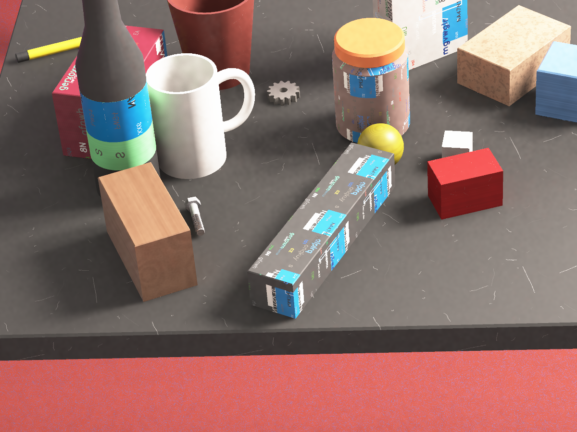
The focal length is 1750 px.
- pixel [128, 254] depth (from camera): 1.5 meters
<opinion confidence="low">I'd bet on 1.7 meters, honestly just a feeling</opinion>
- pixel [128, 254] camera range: 1.5 meters
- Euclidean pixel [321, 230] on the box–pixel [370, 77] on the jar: 0.2 meters
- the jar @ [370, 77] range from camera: 1.6 meters
